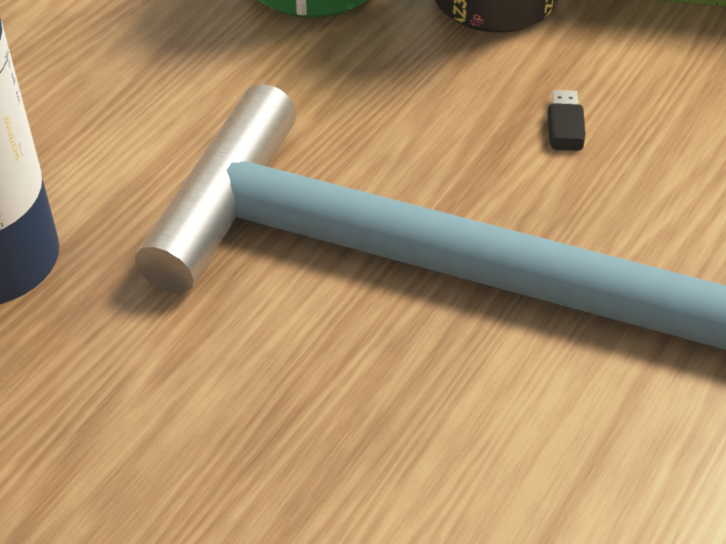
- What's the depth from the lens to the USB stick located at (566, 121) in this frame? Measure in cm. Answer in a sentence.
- In camera coordinates, the USB stick located at (566, 121) has a depth of 58.7cm.
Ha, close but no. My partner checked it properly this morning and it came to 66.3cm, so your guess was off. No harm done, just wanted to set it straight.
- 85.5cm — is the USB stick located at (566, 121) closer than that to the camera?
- Yes.
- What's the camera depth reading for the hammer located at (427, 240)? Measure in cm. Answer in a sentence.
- The hammer located at (427, 240) has a depth from the camera of 58.4cm.
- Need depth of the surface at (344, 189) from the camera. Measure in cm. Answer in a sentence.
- The camera sees the surface at (344, 189) at a depth of 60.2cm.
